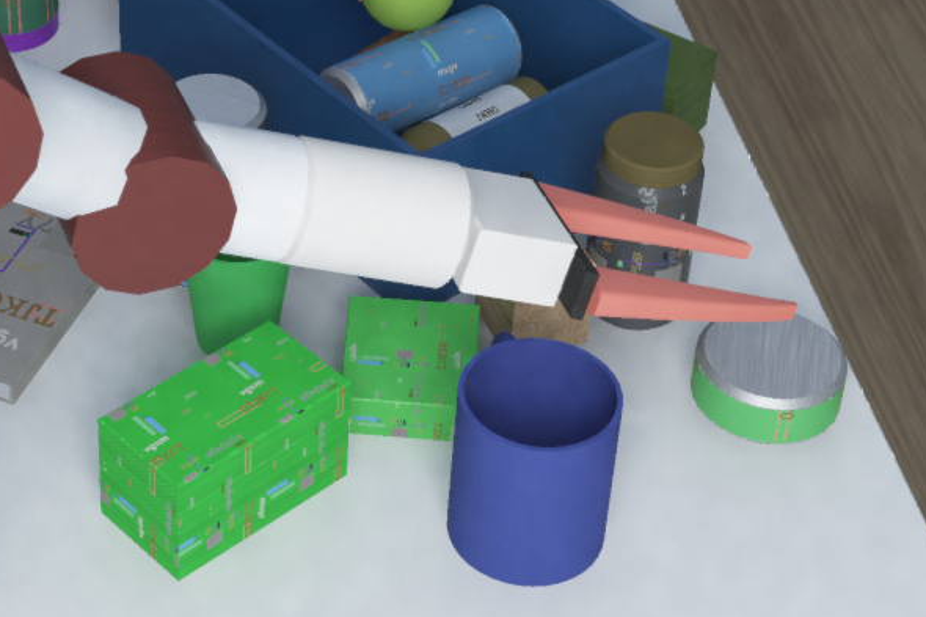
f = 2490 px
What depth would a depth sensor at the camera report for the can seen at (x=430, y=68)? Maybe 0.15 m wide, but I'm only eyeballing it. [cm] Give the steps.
Real size ≈ 5.2 cm
Endpoints: (409, 33), (441, 110)
Apparent size = √((441 − 409)² + (110 − 33)²) = 83 px
Depth = focal length × real size / apparent size = 2490 × 5.2 / 83 = 156.0 cm
